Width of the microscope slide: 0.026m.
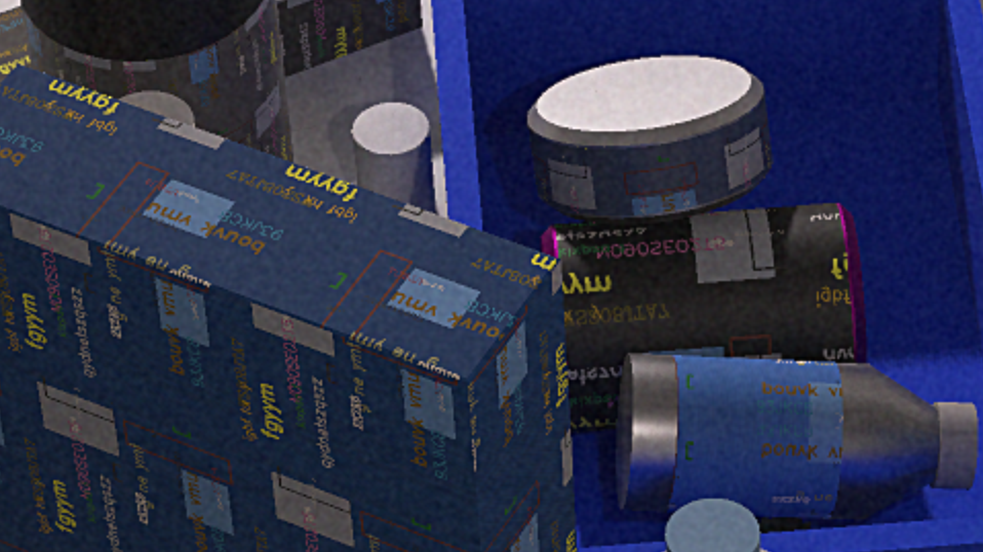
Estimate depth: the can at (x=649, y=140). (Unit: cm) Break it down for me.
Actual size ≈ 8.4 cm
Opposite edges: (532, 157), (767, 123)
Size in pixels = √((767 - 532)² + (157 - 123)²) = 237 px
Focal length ≈ 5220 px
Depth = focal length × actual size / size in pixels = 5220 × 8.4 / 237 = 185.0 cm
